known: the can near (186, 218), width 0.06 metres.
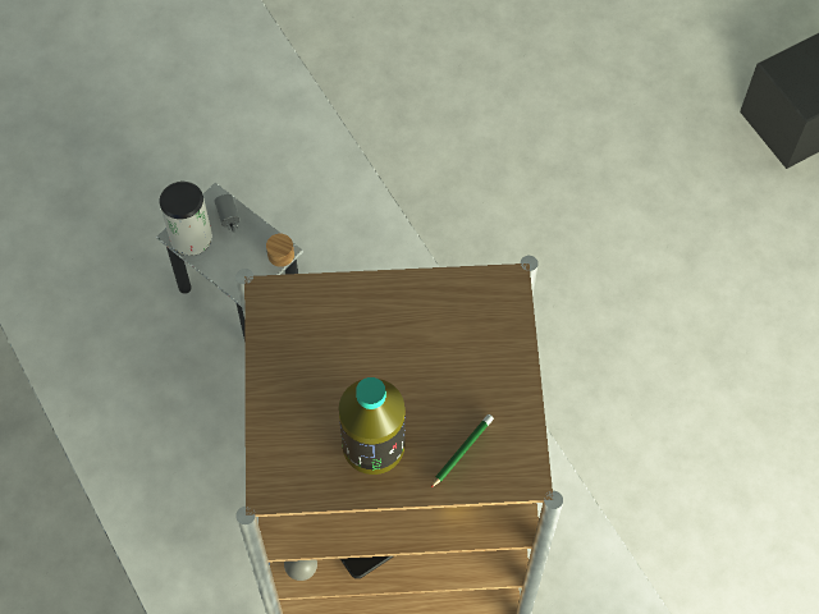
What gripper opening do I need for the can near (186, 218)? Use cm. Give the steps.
Real span ~ 6.0 cm (as stated)
No estimate is needed, so the answer is 6.0 cm.
